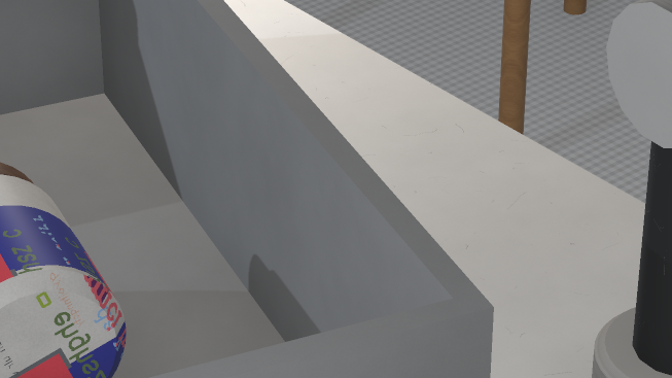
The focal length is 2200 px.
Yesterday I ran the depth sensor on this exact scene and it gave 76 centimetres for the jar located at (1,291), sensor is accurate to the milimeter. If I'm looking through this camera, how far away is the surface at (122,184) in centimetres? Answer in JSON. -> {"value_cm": 94}
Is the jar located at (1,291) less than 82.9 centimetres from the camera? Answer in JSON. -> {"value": true}
